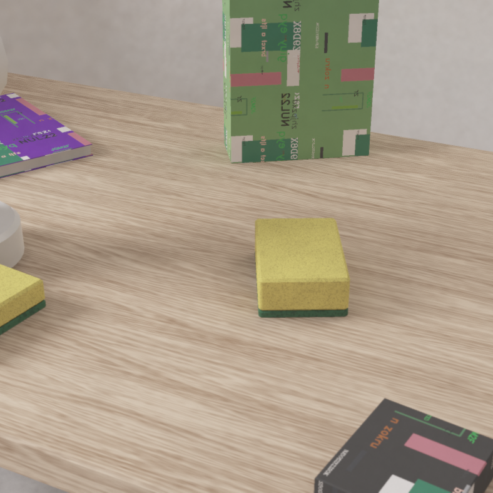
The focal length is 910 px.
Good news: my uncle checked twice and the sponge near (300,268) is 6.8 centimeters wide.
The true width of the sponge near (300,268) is 6.8 centimeters.
